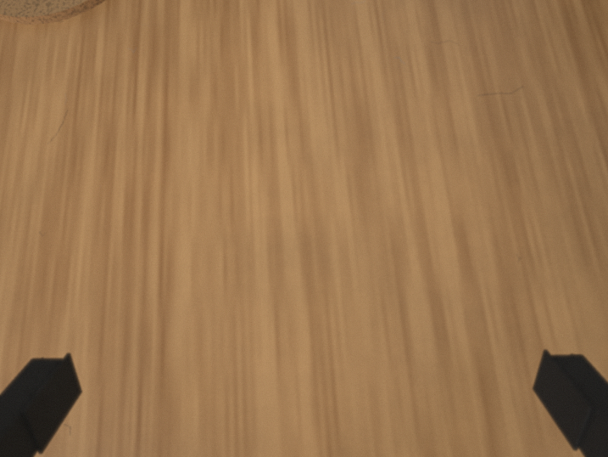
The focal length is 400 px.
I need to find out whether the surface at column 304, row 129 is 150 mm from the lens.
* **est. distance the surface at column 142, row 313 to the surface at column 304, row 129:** 84 mm.
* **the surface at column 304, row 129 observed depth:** 146 mm.
